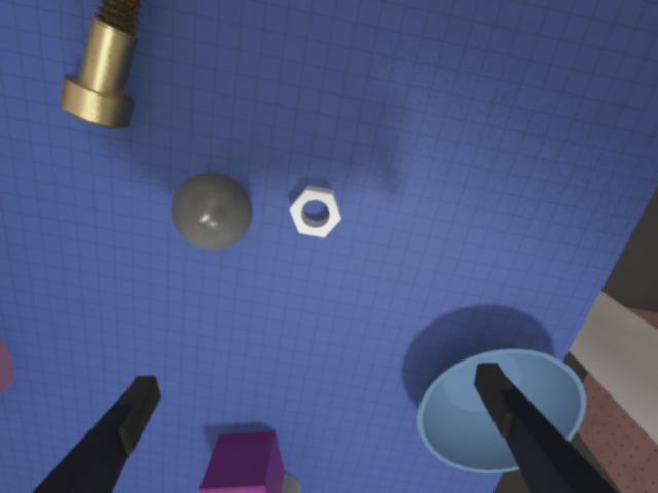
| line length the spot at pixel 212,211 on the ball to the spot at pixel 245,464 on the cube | 19 cm |
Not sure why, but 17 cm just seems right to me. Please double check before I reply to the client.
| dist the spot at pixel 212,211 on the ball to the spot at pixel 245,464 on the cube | 19 cm |
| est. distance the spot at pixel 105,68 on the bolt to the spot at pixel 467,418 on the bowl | 31 cm |
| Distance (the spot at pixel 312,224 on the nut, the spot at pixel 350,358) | 11 cm |
